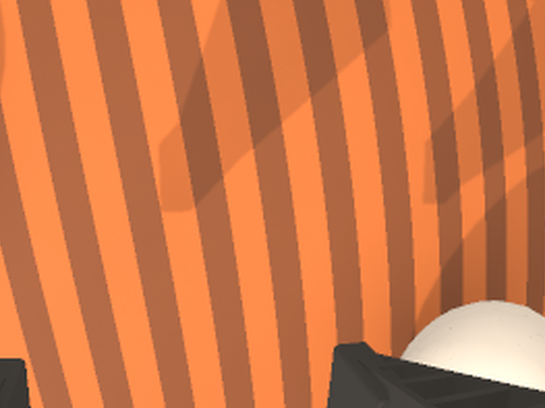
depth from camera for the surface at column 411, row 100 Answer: 17.9 cm
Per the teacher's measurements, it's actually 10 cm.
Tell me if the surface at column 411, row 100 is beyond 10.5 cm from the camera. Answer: no
